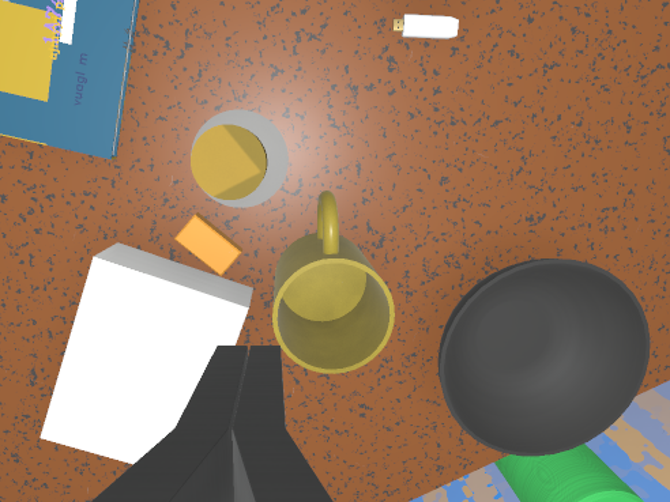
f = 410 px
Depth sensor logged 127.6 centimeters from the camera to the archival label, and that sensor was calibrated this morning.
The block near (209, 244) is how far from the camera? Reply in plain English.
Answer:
The camera is separated from the block near (209, 244) by 29.6 centimeters.
